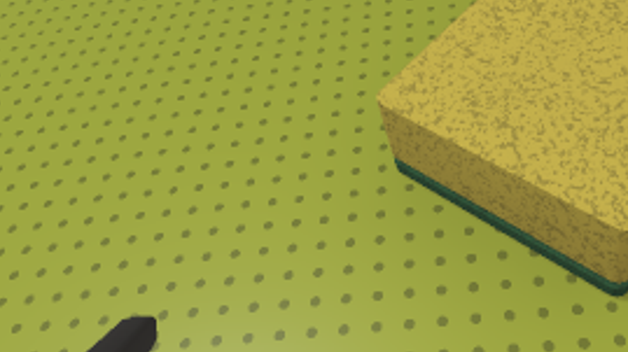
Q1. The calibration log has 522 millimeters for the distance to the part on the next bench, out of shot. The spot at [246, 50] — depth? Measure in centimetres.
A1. Around 24.2cm.

